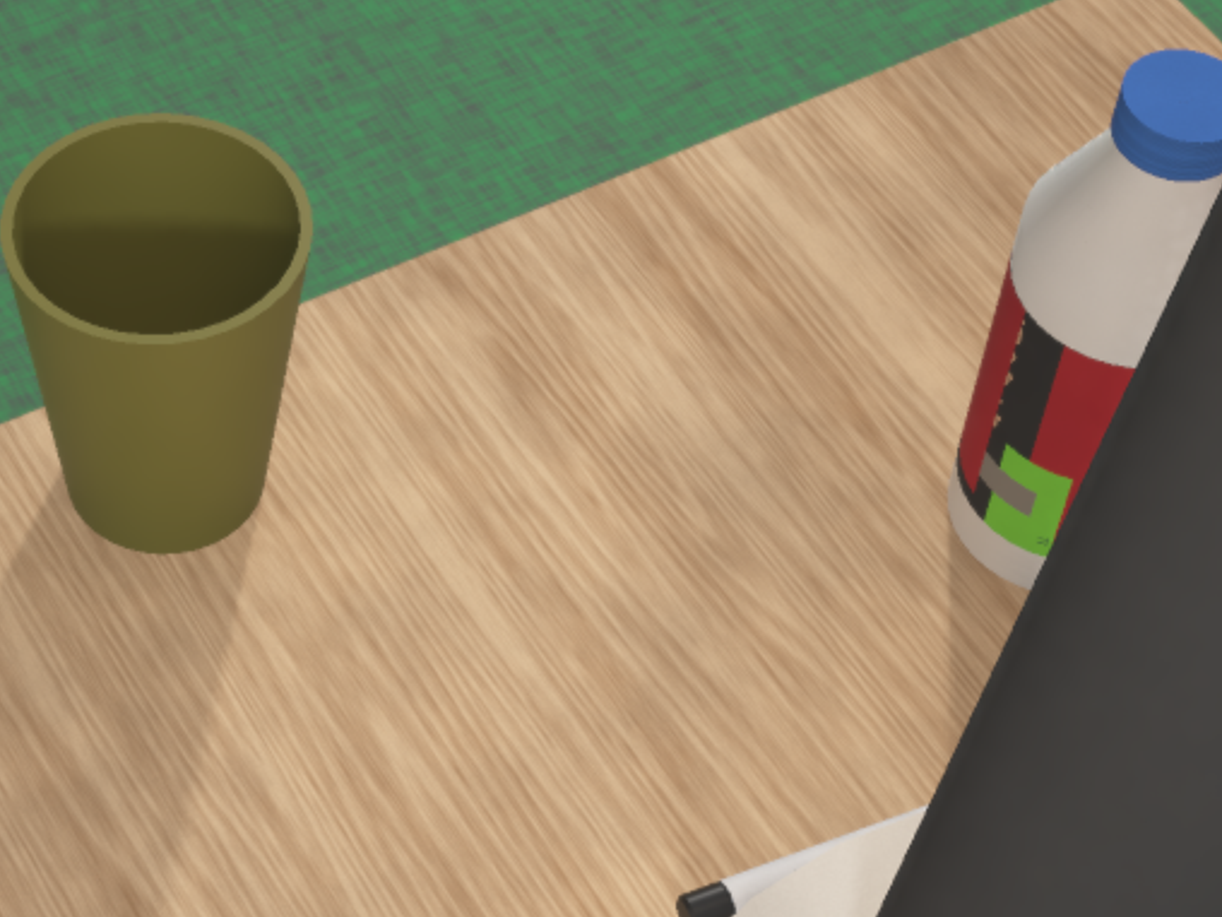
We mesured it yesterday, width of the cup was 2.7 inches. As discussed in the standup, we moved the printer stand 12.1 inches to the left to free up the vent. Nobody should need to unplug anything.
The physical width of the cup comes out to 2.7 inches.
